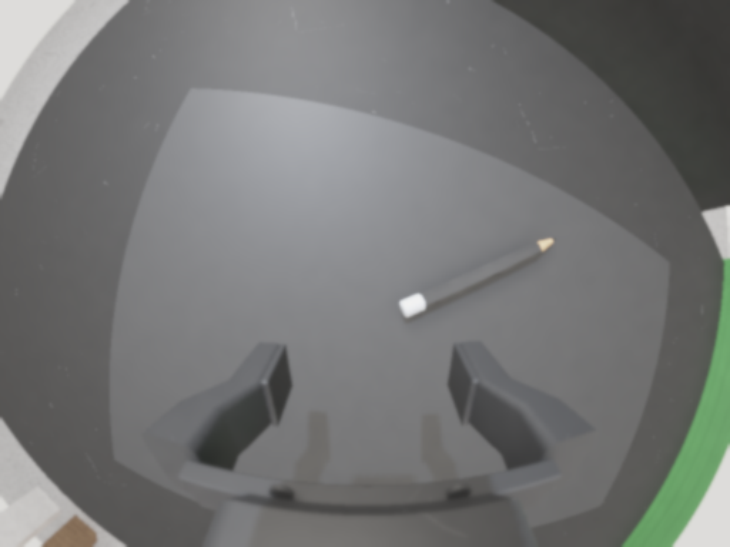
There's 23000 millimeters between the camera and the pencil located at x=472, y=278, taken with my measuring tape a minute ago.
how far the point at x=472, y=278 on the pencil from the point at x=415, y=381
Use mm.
About 80 millimeters
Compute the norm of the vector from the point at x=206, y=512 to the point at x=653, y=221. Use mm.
About 578 millimeters
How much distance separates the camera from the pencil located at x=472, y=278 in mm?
23000 millimeters can't be right. It looks like about 185 millimeters.
